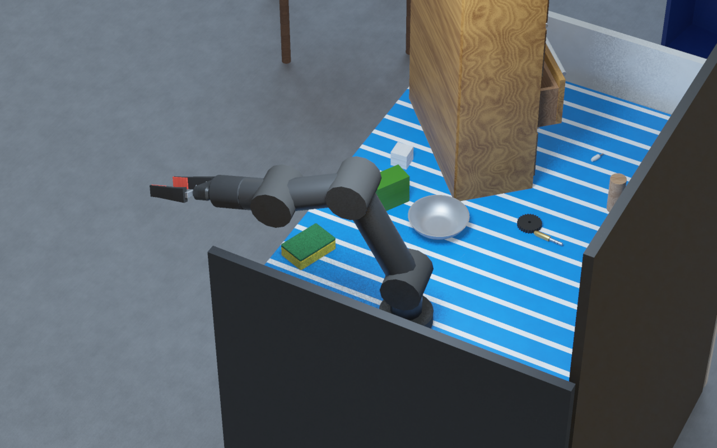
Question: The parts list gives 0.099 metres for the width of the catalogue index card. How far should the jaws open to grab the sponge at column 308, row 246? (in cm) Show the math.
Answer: Depth ≈ 371.8 cm
Edges: (299, 232), (317, 260)
Size in the image = √((317 − 299)² + (260 − 232)²) = 33 px
Focal length ≈ 1820 px
Real size = depth × size in the image ÷ focal length = 371.8 × 33 ÷ 1820 = 6.7 cm
